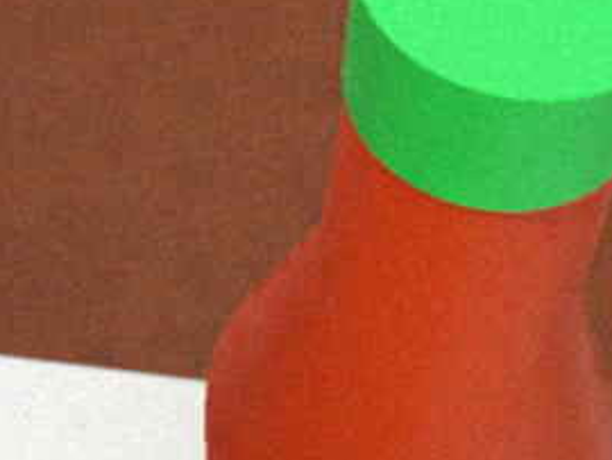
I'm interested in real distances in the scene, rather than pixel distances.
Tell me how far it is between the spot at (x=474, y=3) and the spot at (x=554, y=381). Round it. 6 cm
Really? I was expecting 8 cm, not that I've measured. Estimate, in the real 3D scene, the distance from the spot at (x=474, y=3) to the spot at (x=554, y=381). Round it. 6 cm
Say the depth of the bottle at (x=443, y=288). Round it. 14 cm
